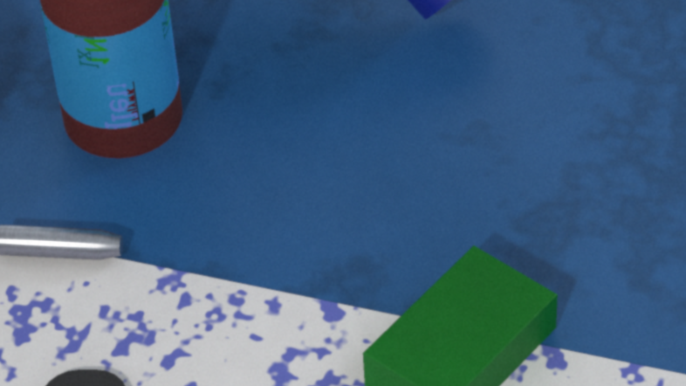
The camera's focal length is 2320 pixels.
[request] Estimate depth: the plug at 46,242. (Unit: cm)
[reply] About 77.5 centimeters
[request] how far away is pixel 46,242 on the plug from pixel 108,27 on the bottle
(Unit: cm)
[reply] About 7.4 centimeters
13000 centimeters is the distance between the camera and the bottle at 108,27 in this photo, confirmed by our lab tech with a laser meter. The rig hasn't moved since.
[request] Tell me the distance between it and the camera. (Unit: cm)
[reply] It looks closer to 76.7 centimeters, so I'd double-check that 13000 centimeters.
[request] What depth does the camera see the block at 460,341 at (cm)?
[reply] About 72.8 centimeters
